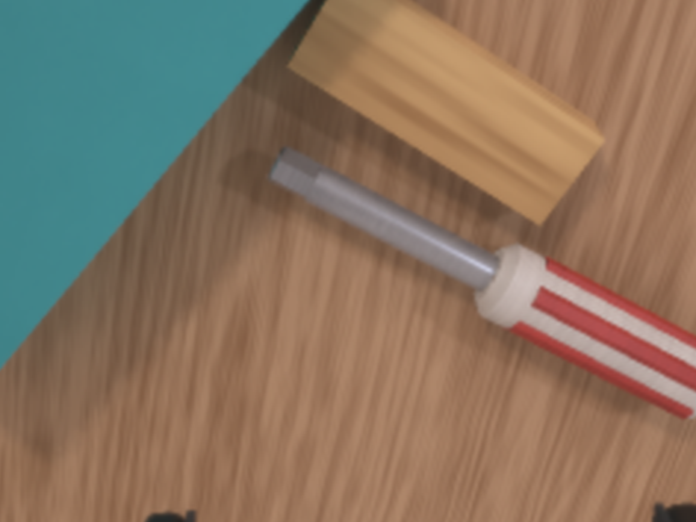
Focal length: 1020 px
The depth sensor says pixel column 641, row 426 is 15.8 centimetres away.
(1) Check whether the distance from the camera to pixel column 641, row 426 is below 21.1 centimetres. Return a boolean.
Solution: True
